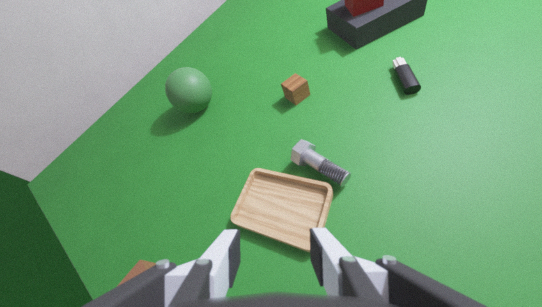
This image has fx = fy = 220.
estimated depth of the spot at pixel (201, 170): 290 mm
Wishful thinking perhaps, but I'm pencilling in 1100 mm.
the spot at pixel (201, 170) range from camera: 290 mm
